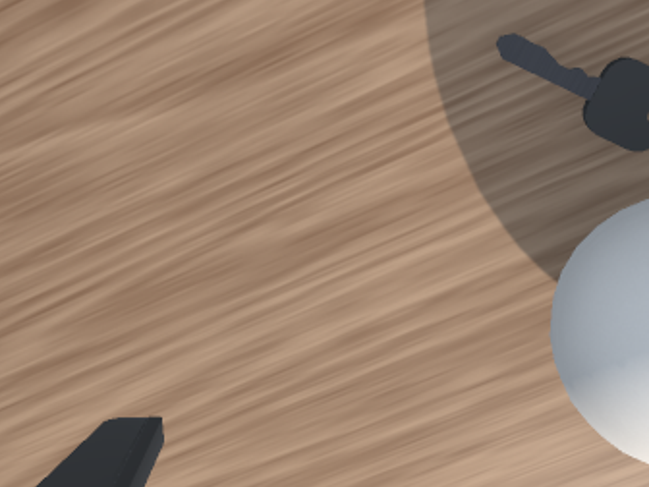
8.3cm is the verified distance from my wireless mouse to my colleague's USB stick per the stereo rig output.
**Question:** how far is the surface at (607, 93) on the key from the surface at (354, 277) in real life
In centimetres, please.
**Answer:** 8.4

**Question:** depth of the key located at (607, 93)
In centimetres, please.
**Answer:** 21.5

